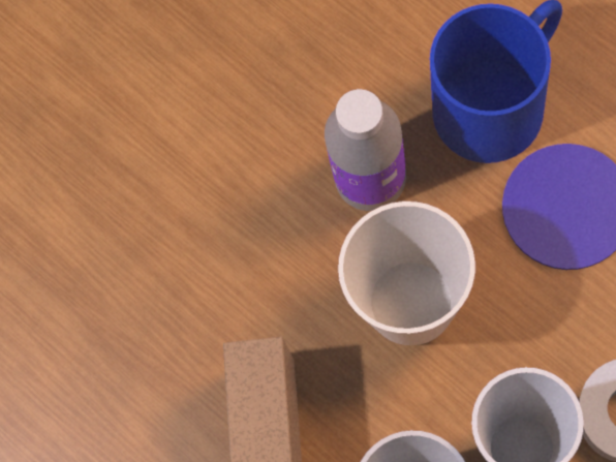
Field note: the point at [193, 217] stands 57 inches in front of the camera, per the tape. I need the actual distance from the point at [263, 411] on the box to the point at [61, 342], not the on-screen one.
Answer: 9.2 inches
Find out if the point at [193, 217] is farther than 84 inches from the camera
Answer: no
